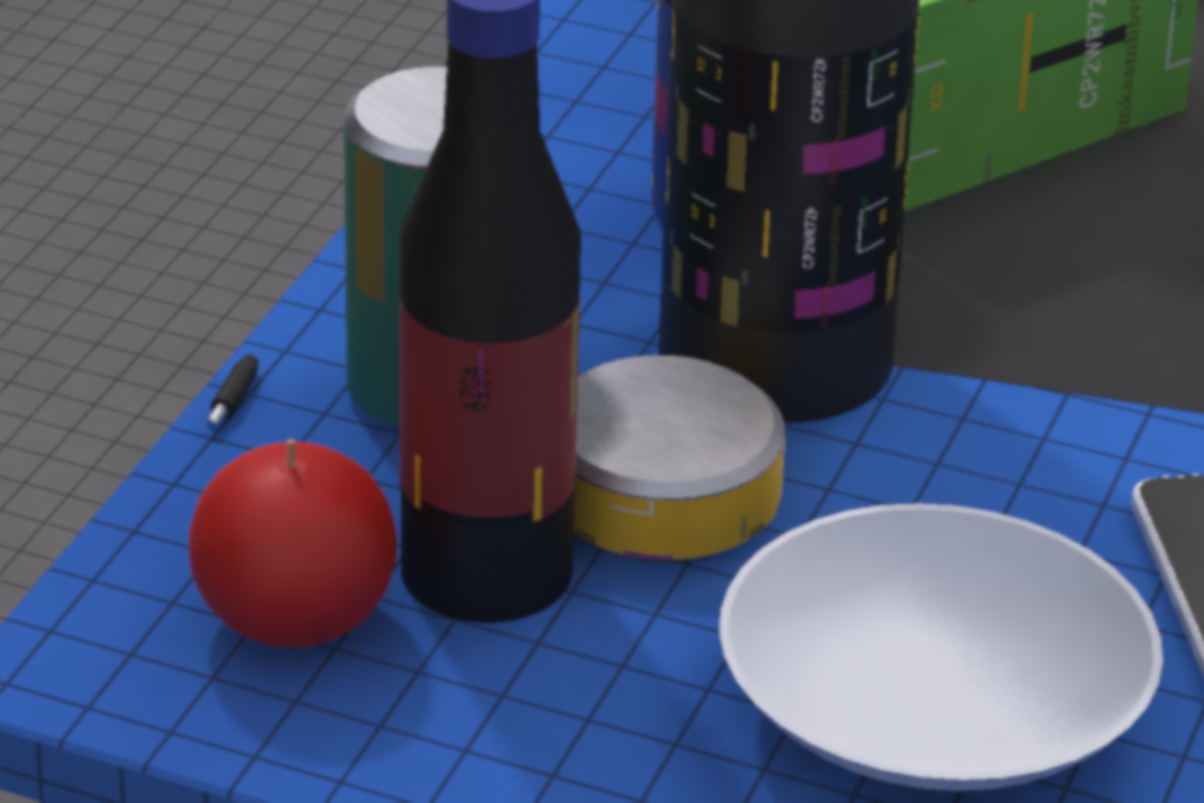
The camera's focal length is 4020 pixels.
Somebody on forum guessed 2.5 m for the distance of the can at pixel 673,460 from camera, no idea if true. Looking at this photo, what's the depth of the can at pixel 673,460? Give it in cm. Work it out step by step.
Real span ~ 7.2 cm
Edges: (577, 457), (783, 463)
Apparent span = sqrt((783 - 577)**2 + (463 - 457)**2) = 206 px
Depth = focal length * real span / apparent span = 4020 * 7.2 / 206 = 140.5 cm
